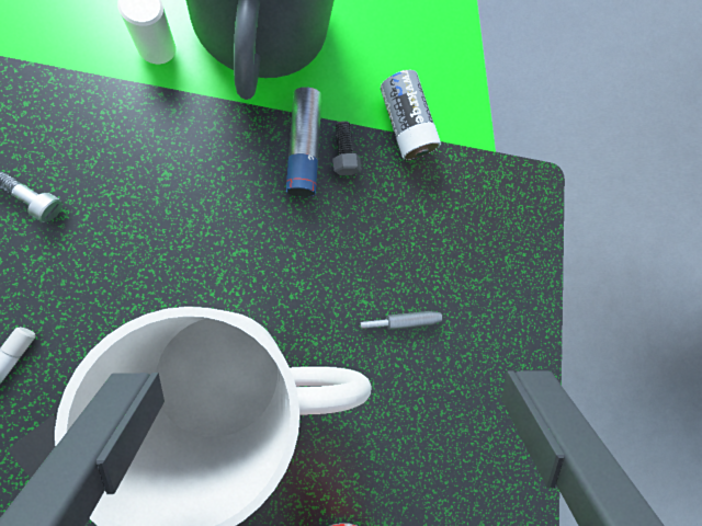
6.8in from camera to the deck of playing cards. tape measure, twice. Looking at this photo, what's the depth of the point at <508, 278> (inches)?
11.3in
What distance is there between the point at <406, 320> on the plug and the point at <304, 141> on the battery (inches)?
5in
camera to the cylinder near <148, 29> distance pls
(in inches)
8.8in
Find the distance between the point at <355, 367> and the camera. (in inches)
10.1in
